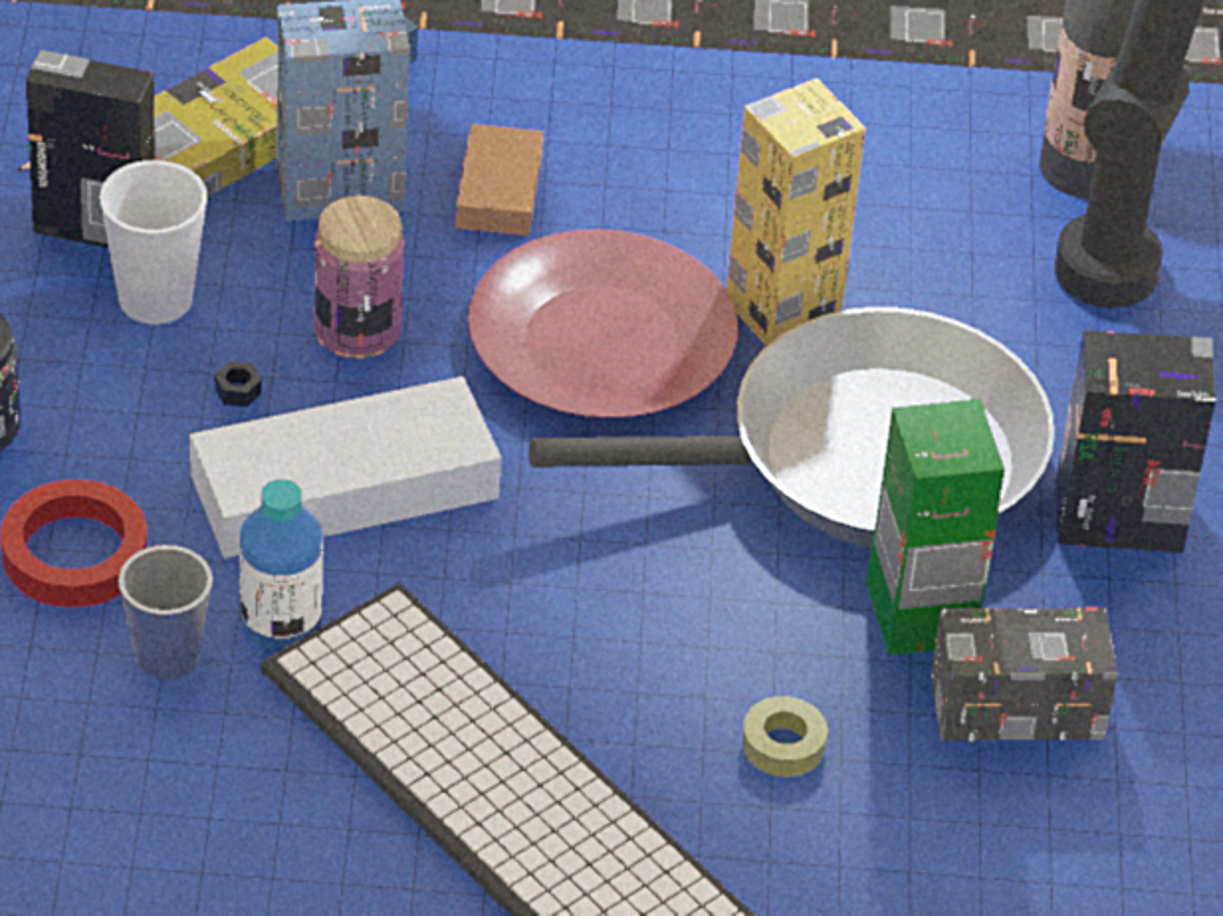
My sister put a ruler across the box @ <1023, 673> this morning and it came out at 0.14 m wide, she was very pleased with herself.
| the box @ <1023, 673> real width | 0.14 m |
